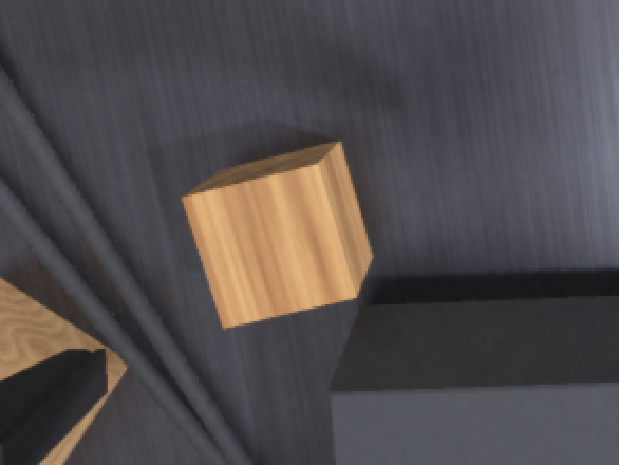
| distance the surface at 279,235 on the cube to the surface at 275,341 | 63 millimetres. |
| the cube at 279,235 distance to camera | 249 millimetres. |
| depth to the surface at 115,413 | 318 millimetres. |
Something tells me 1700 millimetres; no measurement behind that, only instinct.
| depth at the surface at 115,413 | 318 millimetres. |
